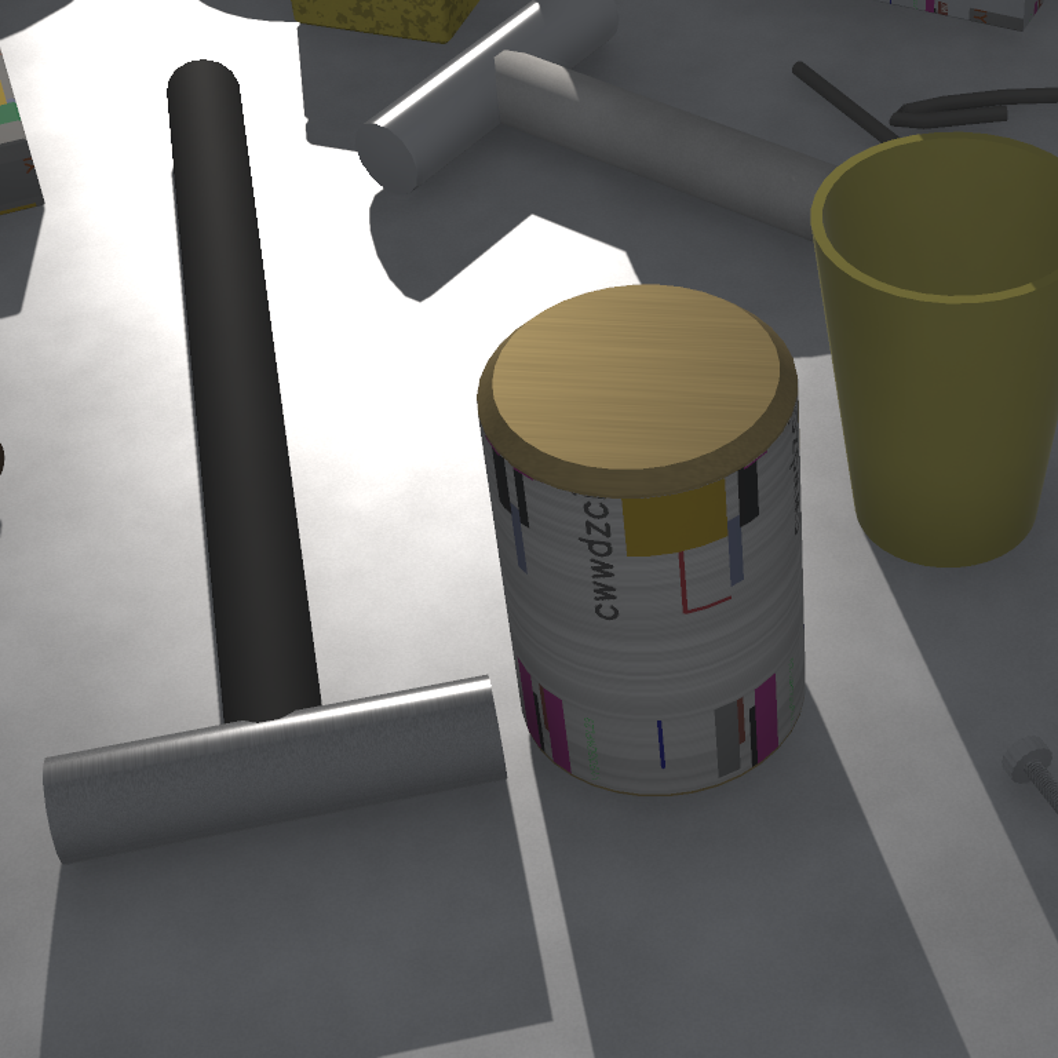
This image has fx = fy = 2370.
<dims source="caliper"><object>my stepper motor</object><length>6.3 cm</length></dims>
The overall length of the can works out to 12.6 cm.
